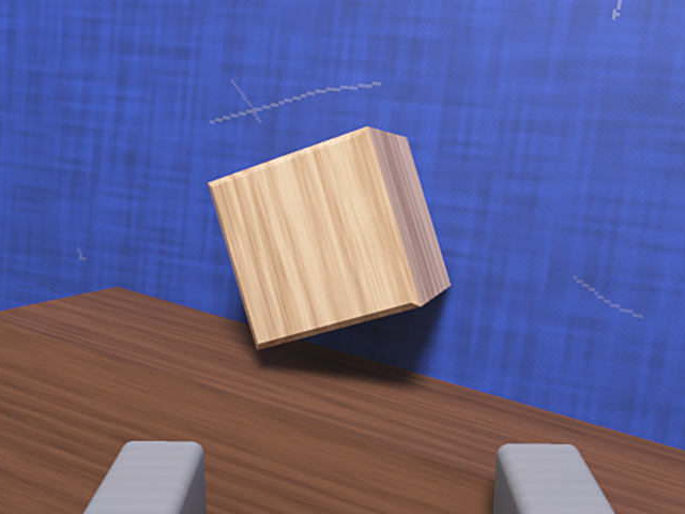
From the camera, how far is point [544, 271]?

About 5.5 inches

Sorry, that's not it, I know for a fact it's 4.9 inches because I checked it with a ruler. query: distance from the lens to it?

4.9 inches

